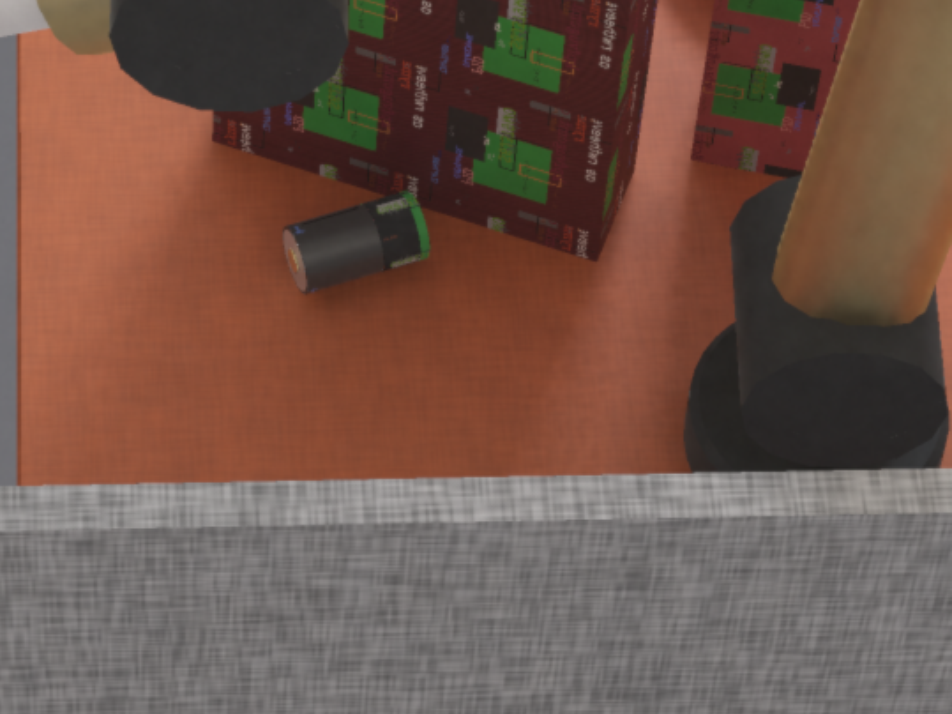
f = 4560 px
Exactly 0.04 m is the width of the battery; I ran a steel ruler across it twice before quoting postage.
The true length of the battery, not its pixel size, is 0.08 m.
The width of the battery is 0.04 m.
